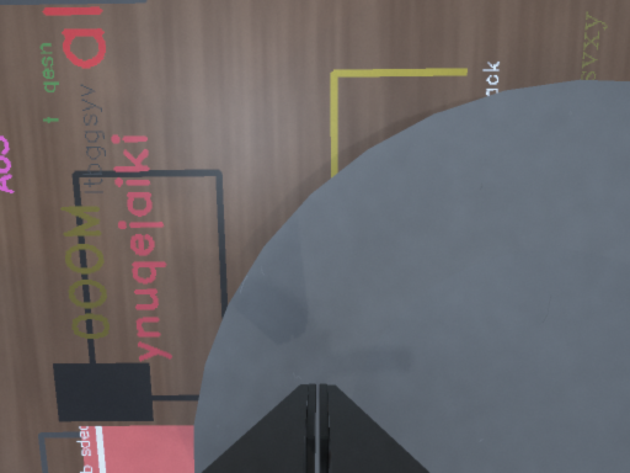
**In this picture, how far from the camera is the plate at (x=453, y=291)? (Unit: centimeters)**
13.2 centimeters.

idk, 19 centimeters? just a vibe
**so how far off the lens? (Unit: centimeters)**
13.2 centimeters.

